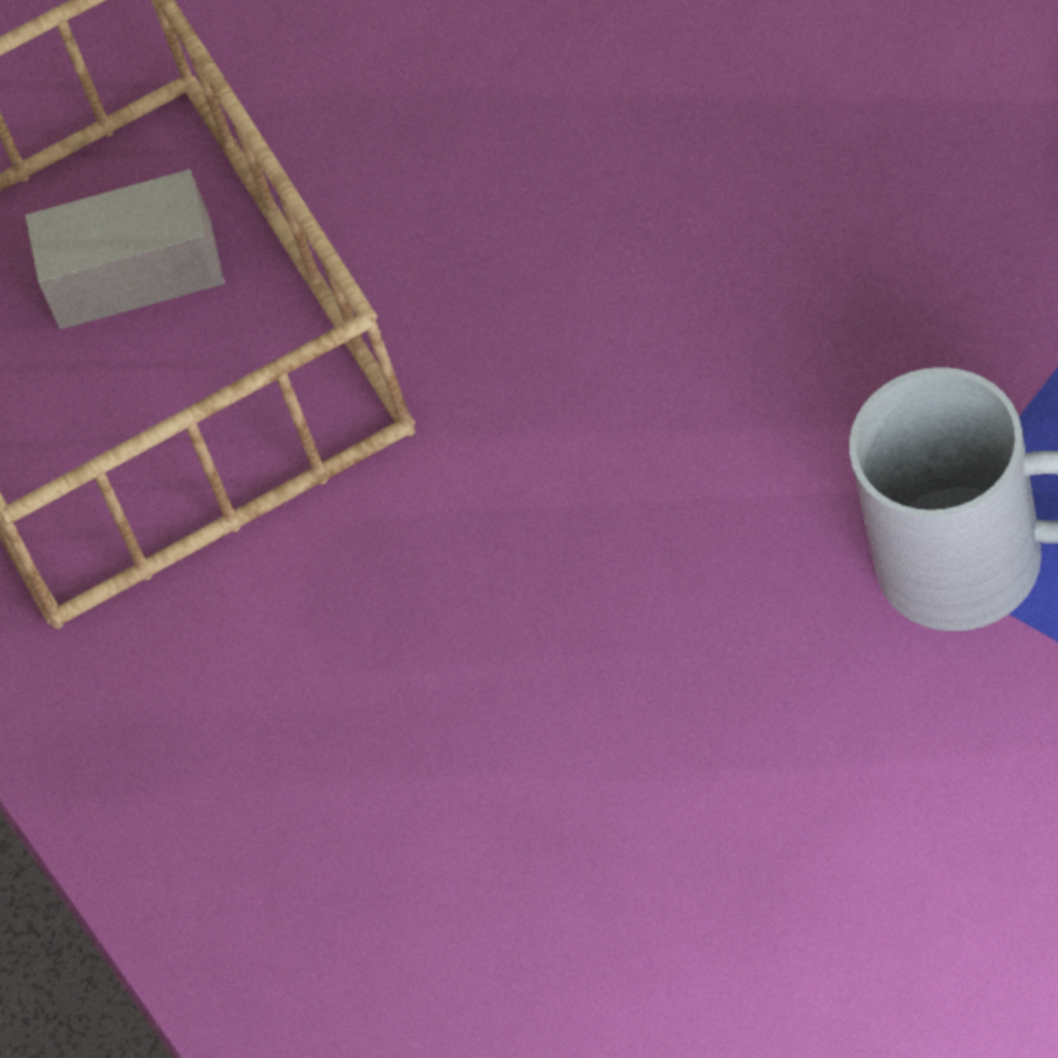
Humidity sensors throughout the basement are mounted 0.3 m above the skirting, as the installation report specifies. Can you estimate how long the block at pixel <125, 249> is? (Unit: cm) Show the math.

Depth ≈ 237.7 cm
Endpoints: (36, 274), (211, 225)
Size in pixels = √((211 − 36)² + (274 − 225)²) = 182 px
Focal length ≈ 5060 px
Physical size = depth × size in pixels ÷ focal length = 237.7 × 182 ÷ 5060 = 8.5 cm
